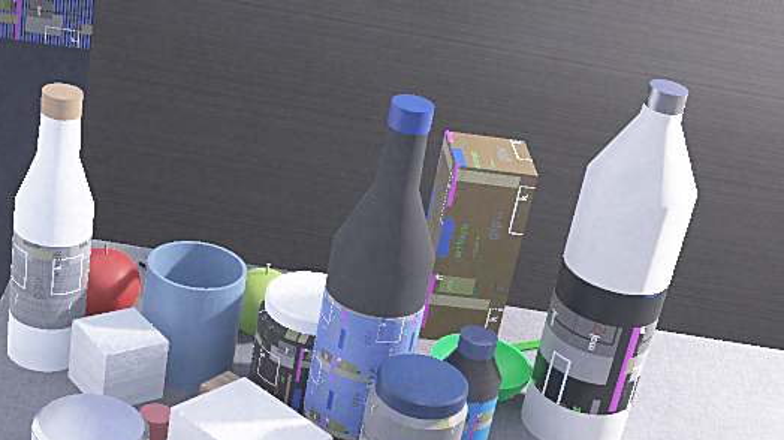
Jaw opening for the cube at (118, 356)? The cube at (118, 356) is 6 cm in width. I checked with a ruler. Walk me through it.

Physical size ≈ 6.0 cm (given)
No estimate is needed, so the answer is 6.0 cm.
